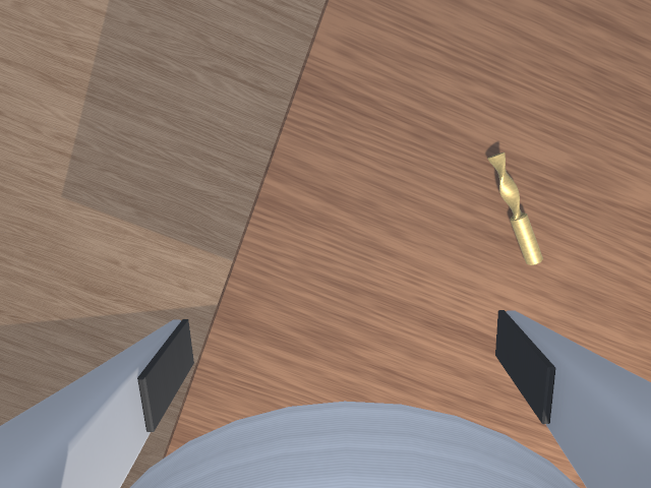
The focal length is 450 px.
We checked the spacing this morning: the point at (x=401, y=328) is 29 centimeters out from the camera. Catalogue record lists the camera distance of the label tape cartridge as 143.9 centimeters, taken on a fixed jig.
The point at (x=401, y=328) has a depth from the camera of 29 centimeters.
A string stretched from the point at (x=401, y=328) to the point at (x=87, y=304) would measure 101.7 centimeters.
